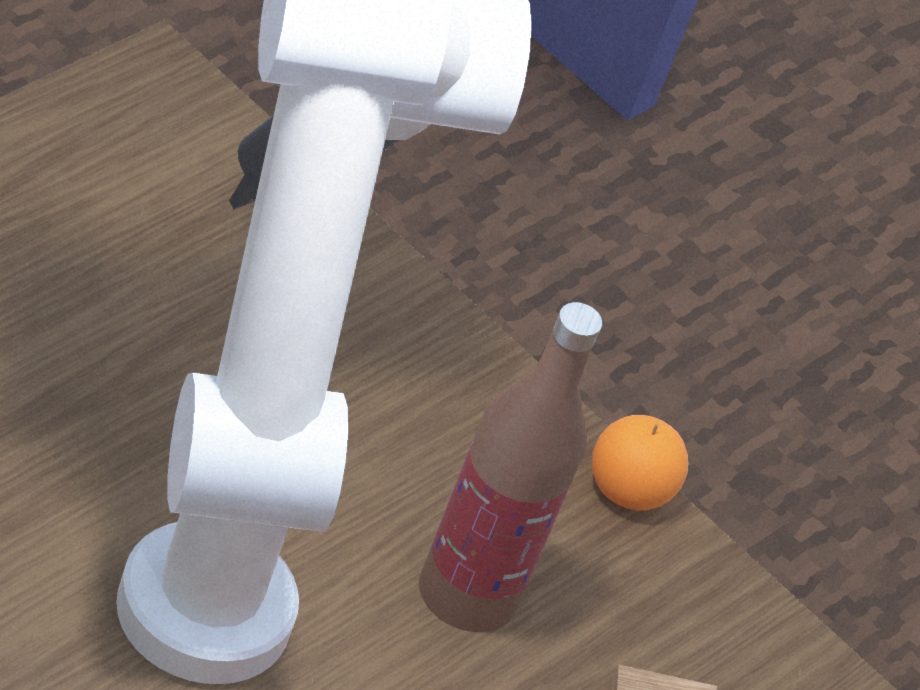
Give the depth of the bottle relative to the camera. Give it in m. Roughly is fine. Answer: 2.6 m
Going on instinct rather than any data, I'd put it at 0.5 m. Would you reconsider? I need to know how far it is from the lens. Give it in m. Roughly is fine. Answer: 2.6 m
